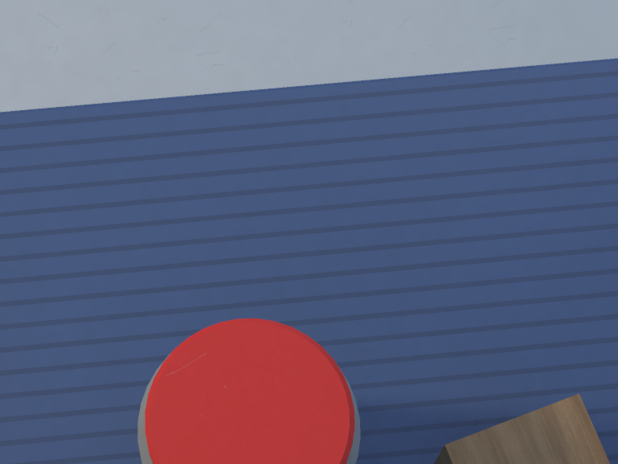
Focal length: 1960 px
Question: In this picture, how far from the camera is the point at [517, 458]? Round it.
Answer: It's about 0.79 meters away.

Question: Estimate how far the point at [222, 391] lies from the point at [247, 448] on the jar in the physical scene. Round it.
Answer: My estimate is 0.02 meters.

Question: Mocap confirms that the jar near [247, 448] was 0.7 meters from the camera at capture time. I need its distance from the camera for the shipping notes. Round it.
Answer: Depth: 0.7 meters.

